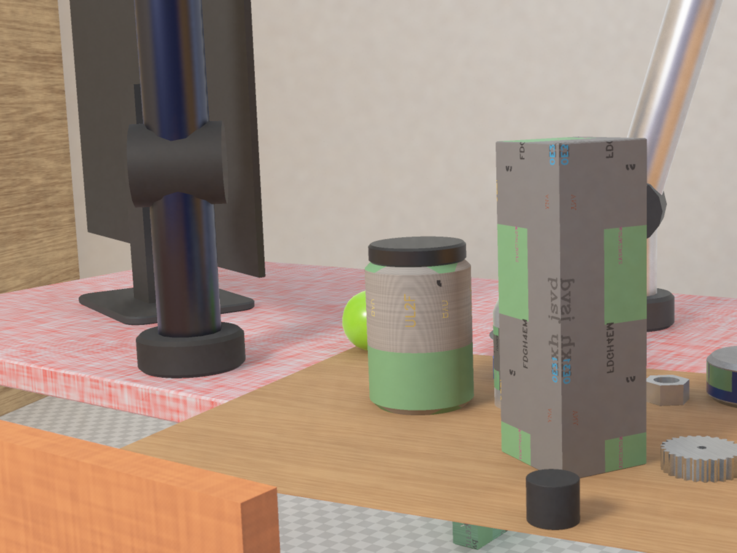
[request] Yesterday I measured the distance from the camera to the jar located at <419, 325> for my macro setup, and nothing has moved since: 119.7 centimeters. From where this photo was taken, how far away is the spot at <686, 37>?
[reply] The camera sees the spot at <686, 37> at a depth of 153.2 centimeters.
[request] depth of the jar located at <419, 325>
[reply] The range from the camera to the jar located at <419, 325> is 119.7 centimeters.
